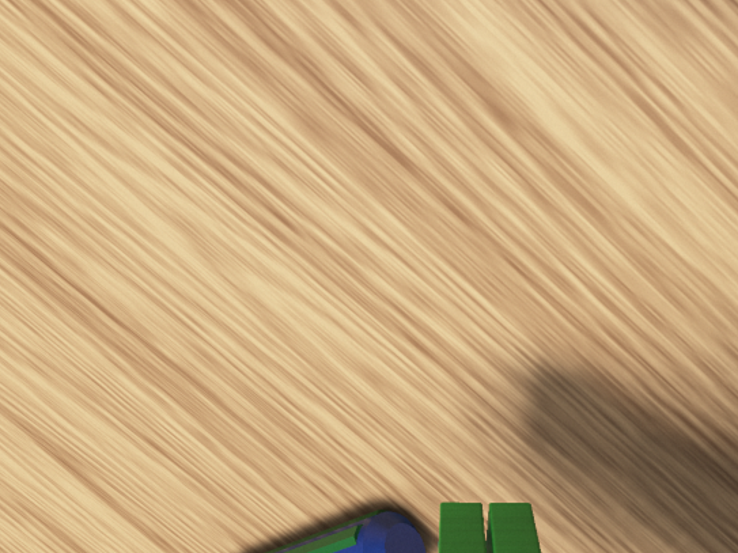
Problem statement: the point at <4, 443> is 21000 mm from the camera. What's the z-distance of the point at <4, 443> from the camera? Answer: About 234 mm, going by the photo. Is 21000 mm a typo?
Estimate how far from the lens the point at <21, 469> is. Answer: 239 mm
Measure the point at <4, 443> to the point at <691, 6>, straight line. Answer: 195 mm
